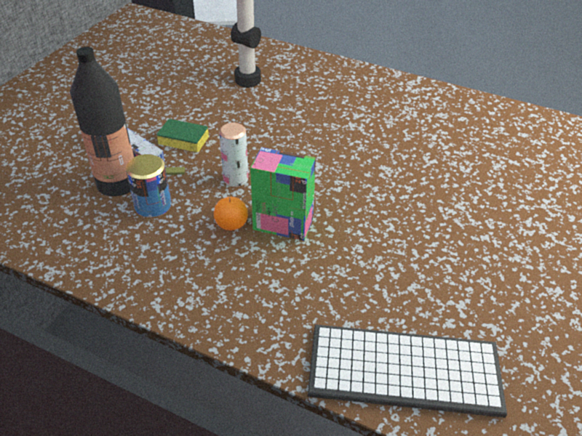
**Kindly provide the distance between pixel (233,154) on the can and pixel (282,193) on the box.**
17.4 cm

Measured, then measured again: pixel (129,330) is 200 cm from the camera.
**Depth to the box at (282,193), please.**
108.3 cm

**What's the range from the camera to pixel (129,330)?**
200 cm

